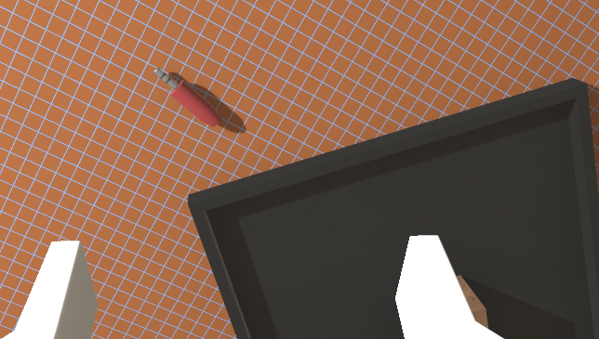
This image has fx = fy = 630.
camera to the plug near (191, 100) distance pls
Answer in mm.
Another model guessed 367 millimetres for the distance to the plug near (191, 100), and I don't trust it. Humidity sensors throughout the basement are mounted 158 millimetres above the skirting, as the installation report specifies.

314 millimetres

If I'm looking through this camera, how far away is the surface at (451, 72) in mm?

340 millimetres

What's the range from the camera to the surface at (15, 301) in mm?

351 millimetres

